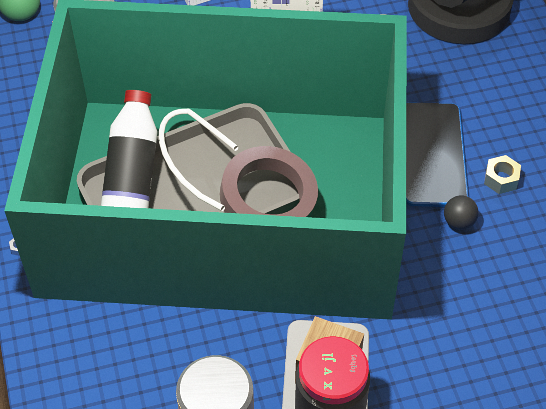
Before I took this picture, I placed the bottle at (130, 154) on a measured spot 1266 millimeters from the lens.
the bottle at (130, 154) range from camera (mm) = 1266
